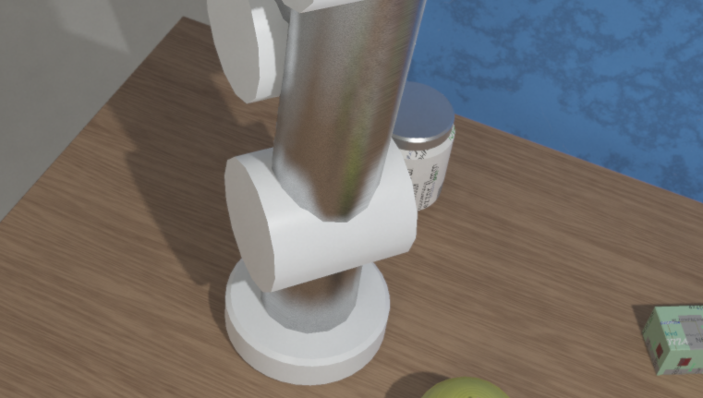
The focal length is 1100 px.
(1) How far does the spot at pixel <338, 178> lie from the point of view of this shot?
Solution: 71.9 centimetres from the camera.
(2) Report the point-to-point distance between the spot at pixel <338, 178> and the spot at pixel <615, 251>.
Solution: Roughly 37.7 centimetres in a straight line.
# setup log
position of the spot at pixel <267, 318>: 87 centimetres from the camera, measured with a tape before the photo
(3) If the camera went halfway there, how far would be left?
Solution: That would be 43.5 centimetres.
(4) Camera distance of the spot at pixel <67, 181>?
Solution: That's 99.1 centimetres.
